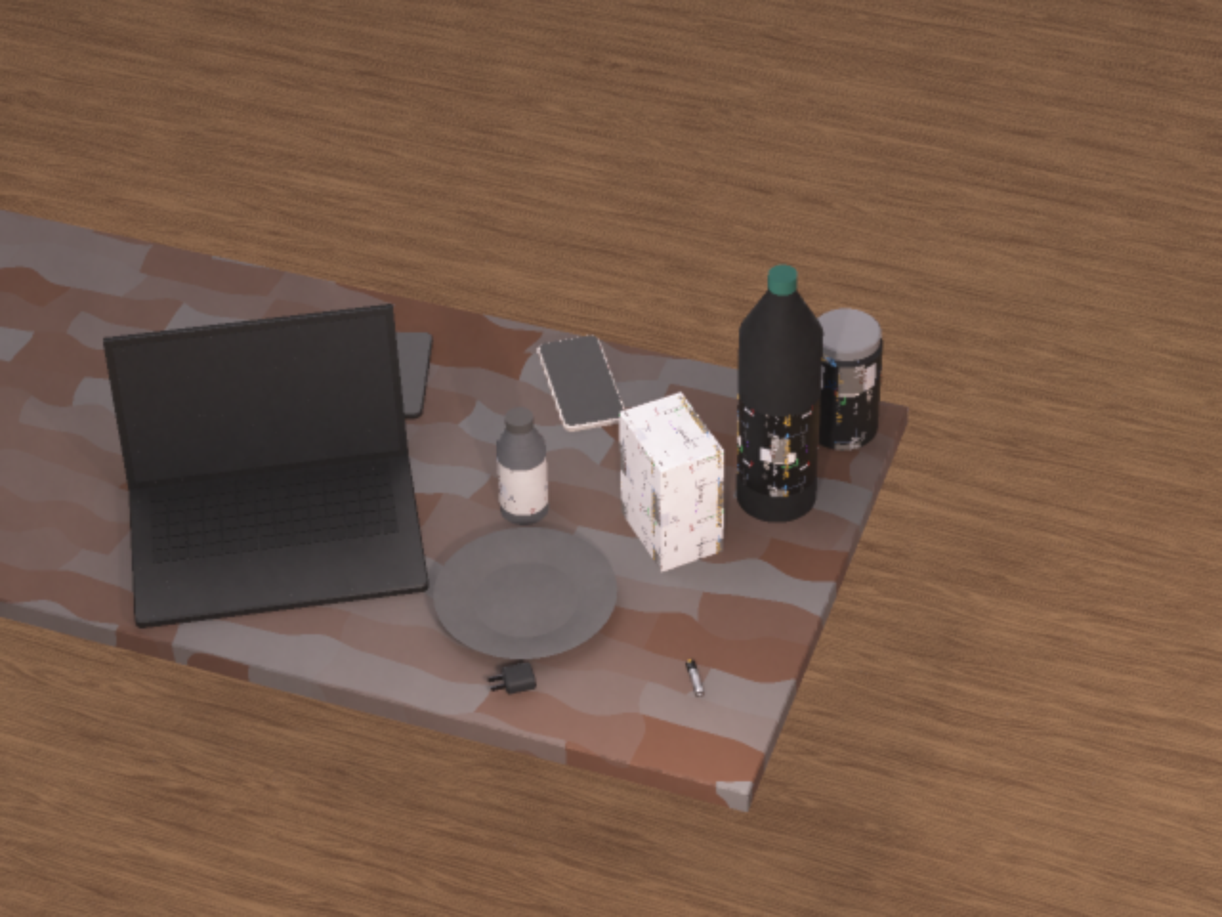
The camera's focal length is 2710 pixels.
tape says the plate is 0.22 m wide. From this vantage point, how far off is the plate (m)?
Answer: 3.3 m
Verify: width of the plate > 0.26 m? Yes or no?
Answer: no
